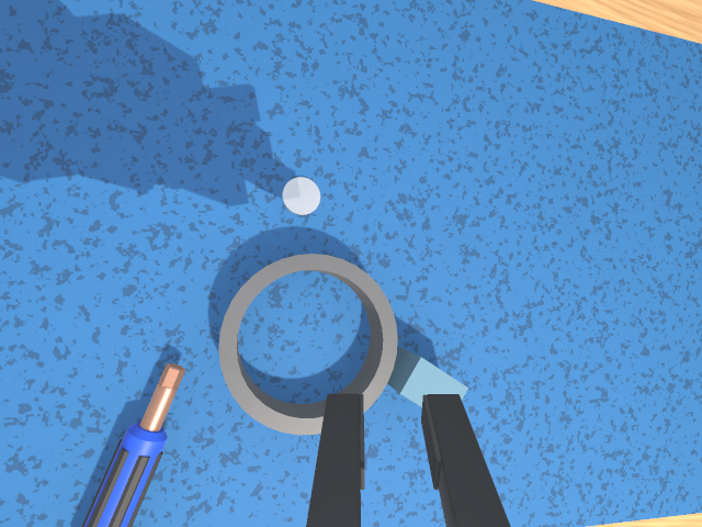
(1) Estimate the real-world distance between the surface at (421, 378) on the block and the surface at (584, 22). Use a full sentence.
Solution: The straight-line distance between the surface at (421, 378) on the block and the surface at (584, 22) is 10.8 inches.
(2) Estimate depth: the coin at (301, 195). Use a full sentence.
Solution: Measured from the camera, the coin at (301, 195) is 9.1 inches away.
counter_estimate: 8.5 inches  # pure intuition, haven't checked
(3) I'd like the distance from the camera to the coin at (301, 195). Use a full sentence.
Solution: The z-distance from the camera to the coin at (301, 195) is 9.1 inches.
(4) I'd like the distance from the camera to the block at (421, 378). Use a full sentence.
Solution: The camera is separated from the block at (421, 378) by 8.4 inches.
